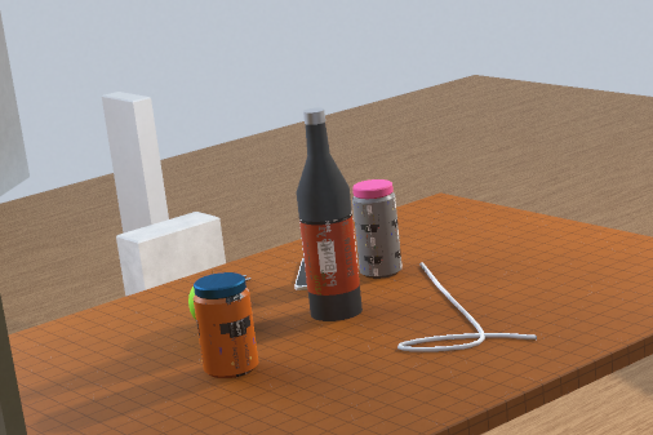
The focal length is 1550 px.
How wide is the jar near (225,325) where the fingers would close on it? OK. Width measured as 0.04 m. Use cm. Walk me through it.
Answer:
Physical size ≈ 4.0 cm (as stated)
There's nothing to calculate: the width is 4.0 cm.
